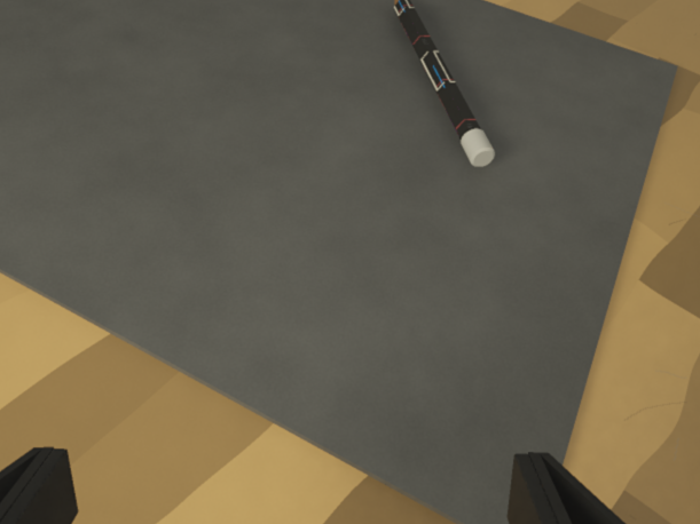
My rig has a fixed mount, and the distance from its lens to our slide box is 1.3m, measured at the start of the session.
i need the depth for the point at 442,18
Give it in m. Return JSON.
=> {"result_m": 0.34}
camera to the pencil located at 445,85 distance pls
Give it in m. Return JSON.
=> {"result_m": 0.281}
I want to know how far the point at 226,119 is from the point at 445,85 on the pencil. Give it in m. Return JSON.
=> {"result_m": 0.099}
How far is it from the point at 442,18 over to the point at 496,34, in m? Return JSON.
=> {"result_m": 0.03}
